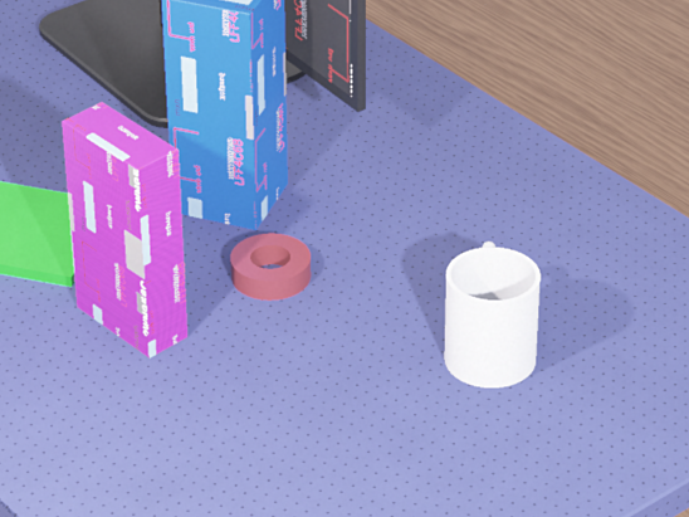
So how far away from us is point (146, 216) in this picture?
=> 6.4 feet
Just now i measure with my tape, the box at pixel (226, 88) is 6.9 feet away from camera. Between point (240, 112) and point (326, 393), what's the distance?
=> 0.8 feet
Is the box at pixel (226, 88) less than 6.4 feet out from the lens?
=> No
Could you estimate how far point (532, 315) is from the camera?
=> 6.5 feet
